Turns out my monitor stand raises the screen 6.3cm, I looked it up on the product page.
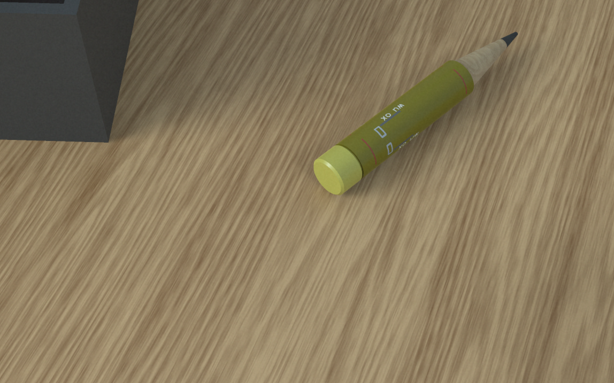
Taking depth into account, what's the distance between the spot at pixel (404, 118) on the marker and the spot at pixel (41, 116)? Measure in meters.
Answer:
Between the spot at pixel (404, 118) on the marker and the spot at pixel (41, 116), the distance is 0.156 m.
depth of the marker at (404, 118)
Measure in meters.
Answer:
Along the camera's viewing axis, the marker at (404, 118) is 0.421 m out.
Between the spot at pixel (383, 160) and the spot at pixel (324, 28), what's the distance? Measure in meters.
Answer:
Straight-line distance, the spot at pixel (383, 160) to the spot at pixel (324, 28): 0.093 m.
